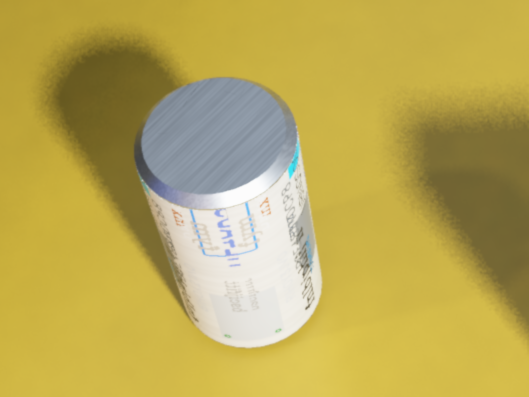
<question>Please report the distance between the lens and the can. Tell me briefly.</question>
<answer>The z-distance from the camera to the can is 485 millimetres.</answer>
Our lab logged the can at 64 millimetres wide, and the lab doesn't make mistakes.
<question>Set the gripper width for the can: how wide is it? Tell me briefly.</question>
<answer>The width across the can works out to 64 millimetres.</answer>
